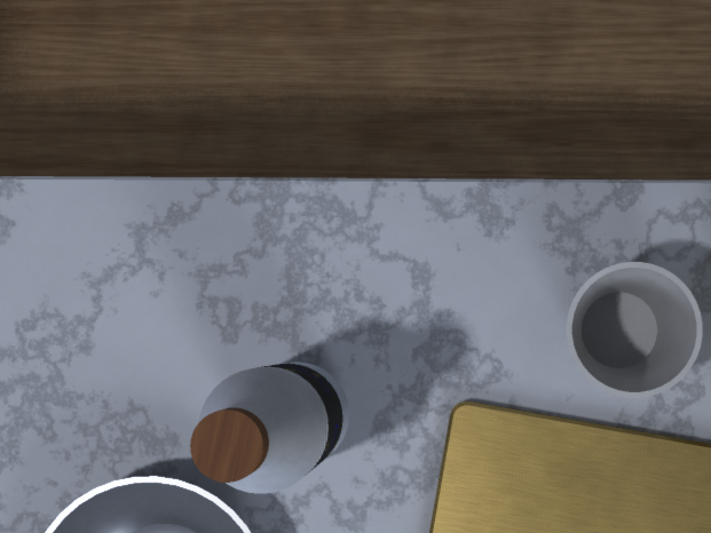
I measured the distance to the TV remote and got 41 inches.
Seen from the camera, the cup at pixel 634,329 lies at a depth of 32 inches.
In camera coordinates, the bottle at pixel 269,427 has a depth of 24 inches.
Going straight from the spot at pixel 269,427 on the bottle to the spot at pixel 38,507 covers 10 inches.
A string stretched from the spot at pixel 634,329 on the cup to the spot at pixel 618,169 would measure 34 inches.
